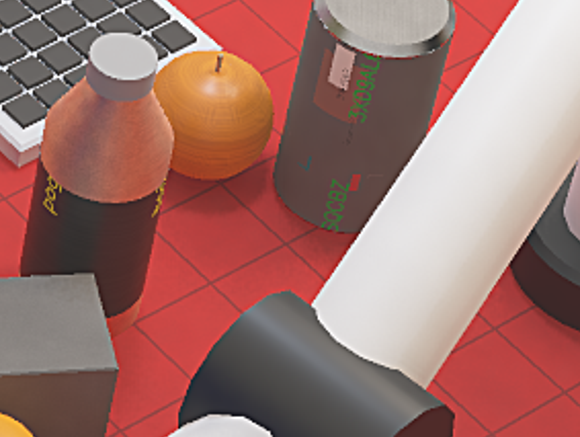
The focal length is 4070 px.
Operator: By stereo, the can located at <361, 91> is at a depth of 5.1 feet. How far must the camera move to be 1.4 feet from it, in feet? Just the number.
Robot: 3.7
